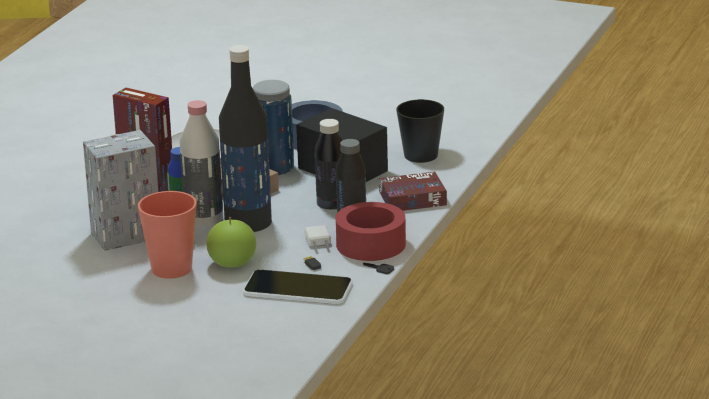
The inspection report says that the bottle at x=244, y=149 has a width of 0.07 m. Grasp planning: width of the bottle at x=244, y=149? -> 0.07 m wide.
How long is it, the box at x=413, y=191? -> It's 0.1 m long.
